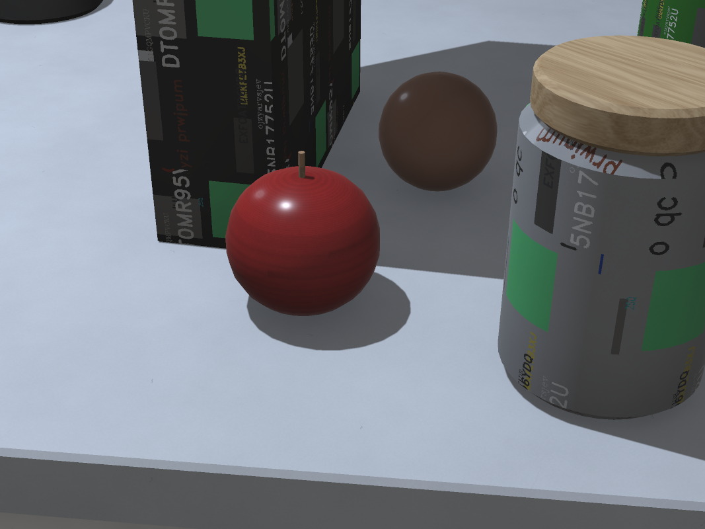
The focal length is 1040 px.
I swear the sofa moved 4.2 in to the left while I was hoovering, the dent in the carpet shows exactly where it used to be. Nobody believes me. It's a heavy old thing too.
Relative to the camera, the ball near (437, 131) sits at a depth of 18.6 in.
